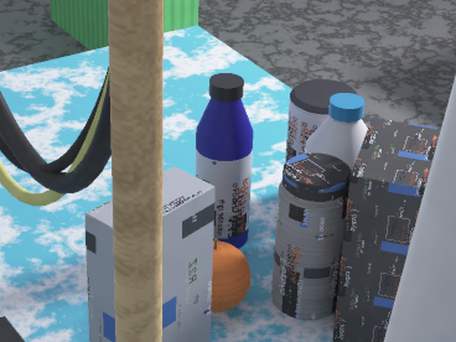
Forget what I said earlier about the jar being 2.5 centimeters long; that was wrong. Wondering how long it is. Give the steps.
Distance from the camera ≈ 96.0 cm
Edges: (299, 319), (318, 153)
Size in pixels = √((318 - 299)² + (319 - 153)²) = 167 px
Focal length ≈ 1160 px
True size = distance from the camera · size in pixels / focal length = 96.0 · 167 / 1160 = 13.8 cm
